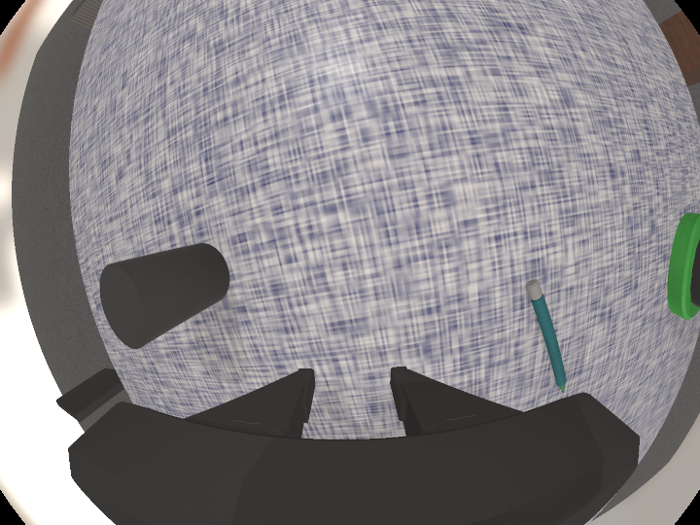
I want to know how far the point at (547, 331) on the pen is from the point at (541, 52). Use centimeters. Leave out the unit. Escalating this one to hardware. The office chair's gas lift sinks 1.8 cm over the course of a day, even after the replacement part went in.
15.5
